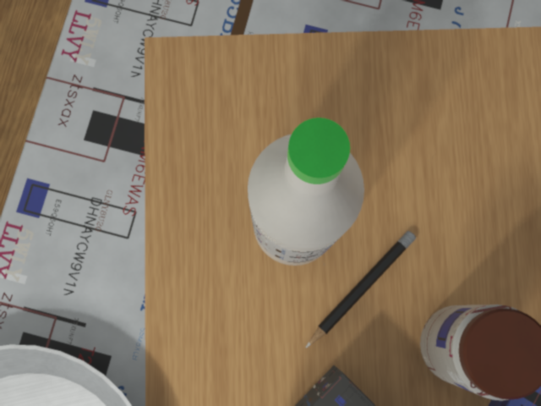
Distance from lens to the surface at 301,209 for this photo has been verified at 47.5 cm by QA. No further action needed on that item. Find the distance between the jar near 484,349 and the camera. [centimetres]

57.3 cm

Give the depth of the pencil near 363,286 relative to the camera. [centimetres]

72.5 cm

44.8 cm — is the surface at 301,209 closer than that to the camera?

no

